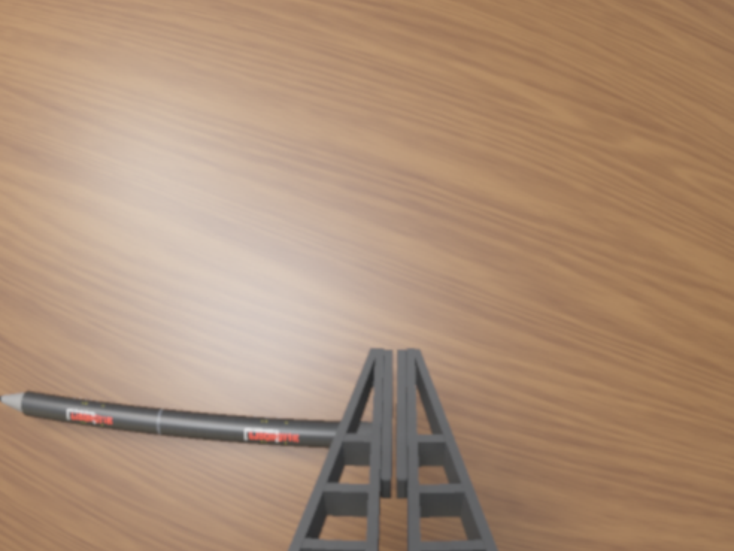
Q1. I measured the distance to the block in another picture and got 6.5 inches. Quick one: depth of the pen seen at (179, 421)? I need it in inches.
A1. 7

